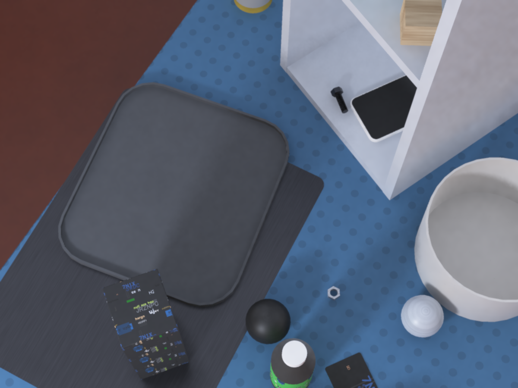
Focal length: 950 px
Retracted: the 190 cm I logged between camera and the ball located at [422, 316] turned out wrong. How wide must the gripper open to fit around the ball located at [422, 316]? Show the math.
Distance ≈ 127.0 cm
Edges: (401, 316), (443, 316)
Apparent span = 443 − 401 = 42 px
Real span = distance × apparent span ÷ focal length = 127.0 × 42 ÷ 950 = 5.6 cm
